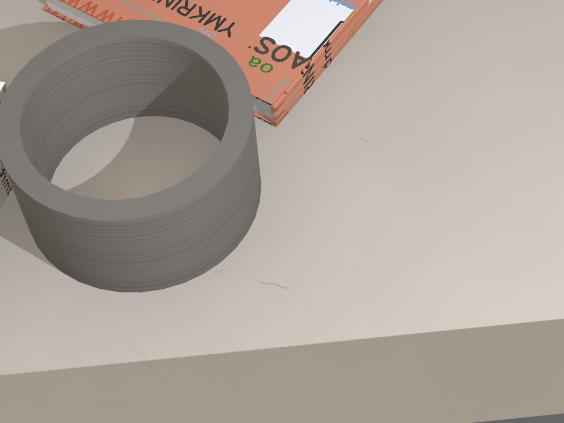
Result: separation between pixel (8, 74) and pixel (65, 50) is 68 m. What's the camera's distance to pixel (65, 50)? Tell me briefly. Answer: 446 millimetres from the camera.
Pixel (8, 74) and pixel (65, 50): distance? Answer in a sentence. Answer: Roughly 68 millimetres. The 68 m figure must have the wrong number or unit.
